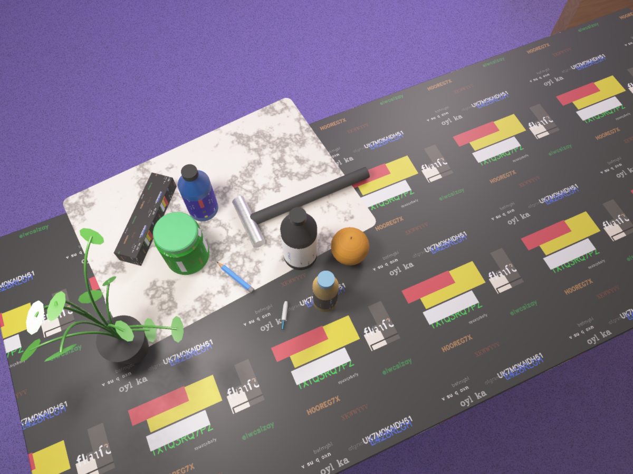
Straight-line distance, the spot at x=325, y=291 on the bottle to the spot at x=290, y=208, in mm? ~230 millimeters
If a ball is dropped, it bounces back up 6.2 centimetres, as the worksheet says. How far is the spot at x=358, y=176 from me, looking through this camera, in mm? ~1155 millimeters
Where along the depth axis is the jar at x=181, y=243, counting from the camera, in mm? ~990 millimeters
